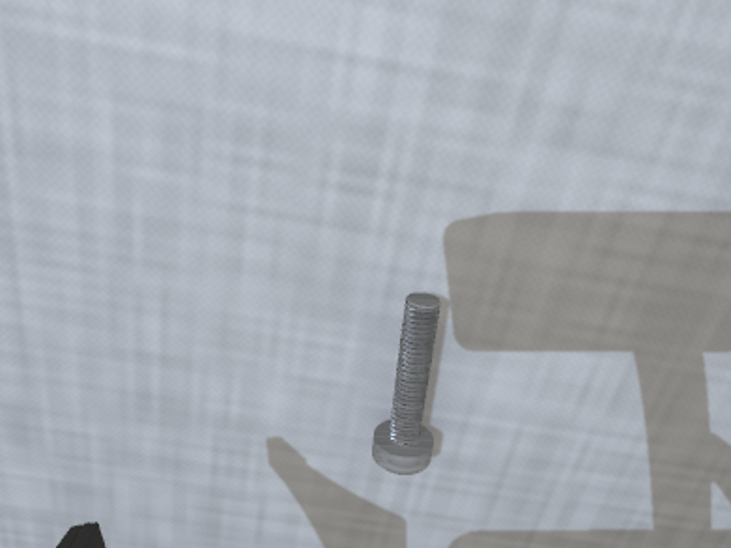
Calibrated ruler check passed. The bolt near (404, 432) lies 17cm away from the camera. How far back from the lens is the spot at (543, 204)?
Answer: 15.7cm.
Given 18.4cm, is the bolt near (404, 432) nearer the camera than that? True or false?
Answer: True.
